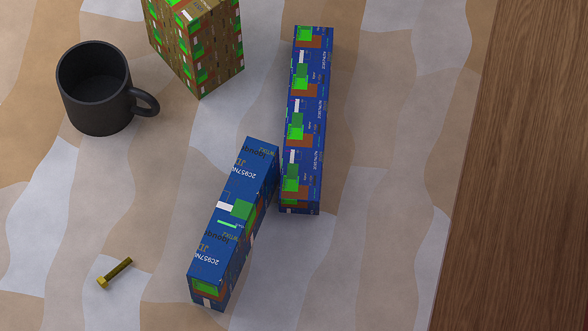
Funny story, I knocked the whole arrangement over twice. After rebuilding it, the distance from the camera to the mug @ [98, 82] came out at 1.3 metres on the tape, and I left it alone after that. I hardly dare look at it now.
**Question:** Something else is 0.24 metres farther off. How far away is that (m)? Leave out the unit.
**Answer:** 1.54

